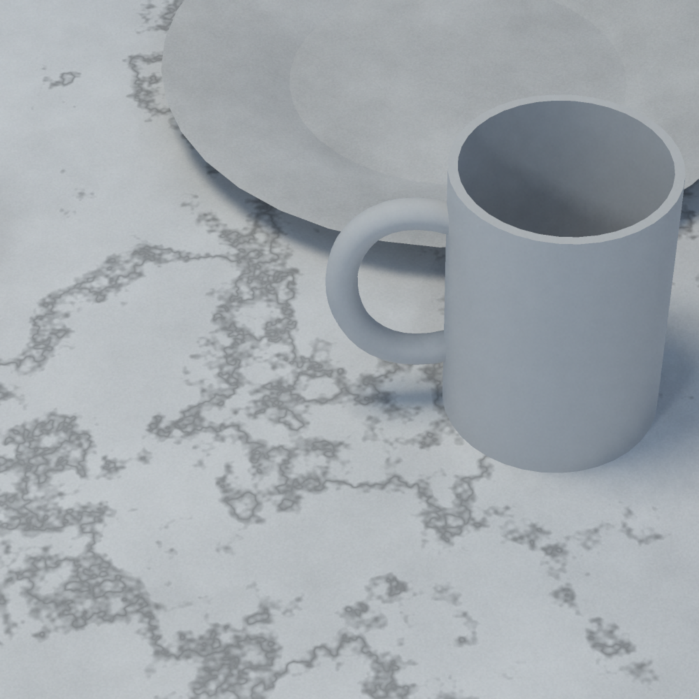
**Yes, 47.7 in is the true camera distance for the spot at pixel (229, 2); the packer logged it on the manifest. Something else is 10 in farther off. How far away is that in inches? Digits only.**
57.7

